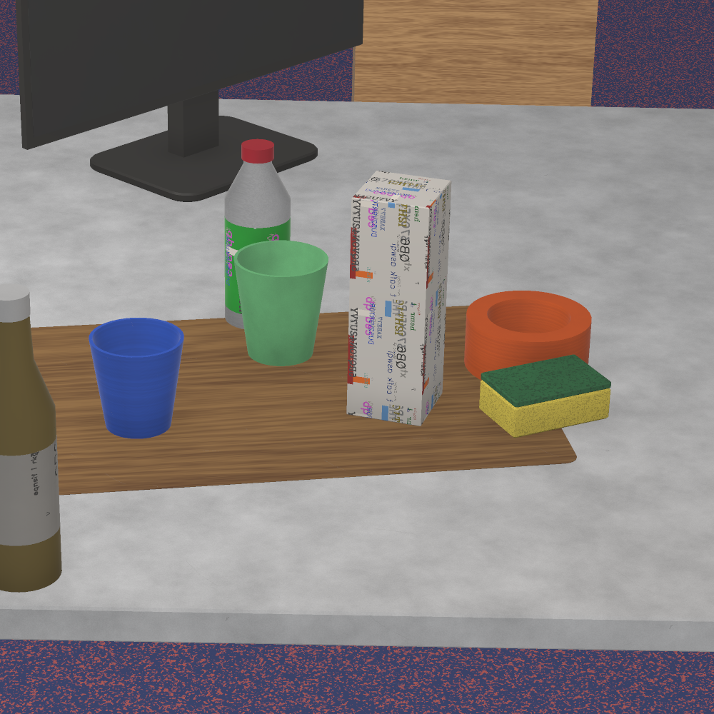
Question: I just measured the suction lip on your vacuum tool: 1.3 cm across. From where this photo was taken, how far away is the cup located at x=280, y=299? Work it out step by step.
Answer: Real size: about 7.2 cm
Edges: (240, 303), (320, 303)
Size in the image = 320 - 240 = 80 px
Focal length: about 2220 px
Distance = focal length * real size / size in the image = 2220 * 7.2 / 80 = 199.8 cm
